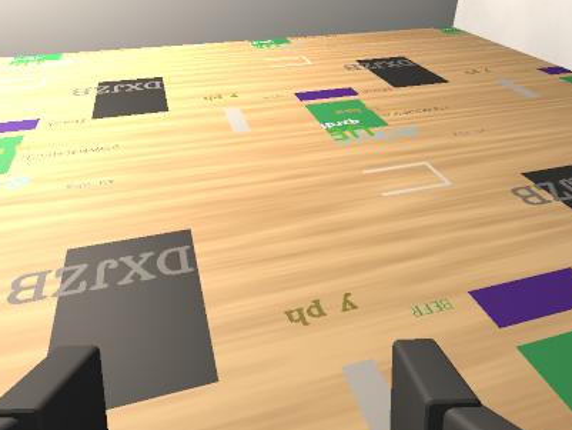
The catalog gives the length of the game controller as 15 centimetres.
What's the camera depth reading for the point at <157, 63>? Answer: Approximately 38.1 centimetres
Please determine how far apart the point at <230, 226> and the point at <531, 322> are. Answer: Approximately 11.6 centimetres
